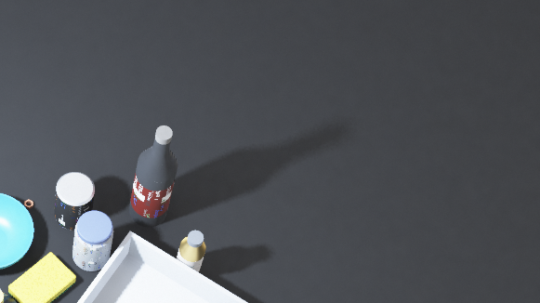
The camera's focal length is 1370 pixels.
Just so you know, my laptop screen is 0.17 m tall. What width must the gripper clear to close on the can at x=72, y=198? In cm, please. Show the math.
Distance: about 261.3 cm
Opposite edges: (55, 199), (92, 202)
Span in pixels = sqrt((92 - 55)^2 + (202 - 199)^2) = 37 px
True span = distance * span in pixels / focal length = 261.3 * 37 / 1370 = 7.1 cm
